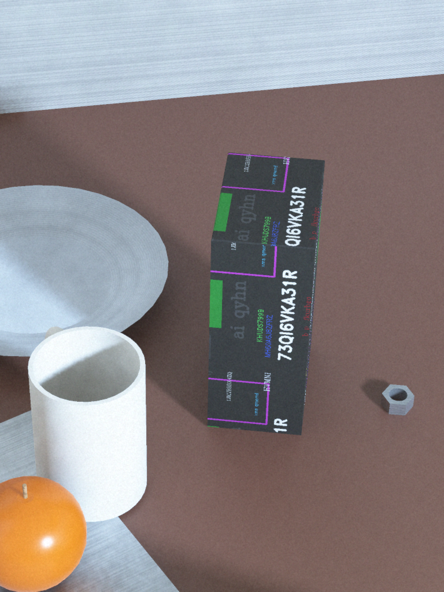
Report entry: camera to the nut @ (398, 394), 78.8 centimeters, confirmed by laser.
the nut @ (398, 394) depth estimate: 78.8 centimeters
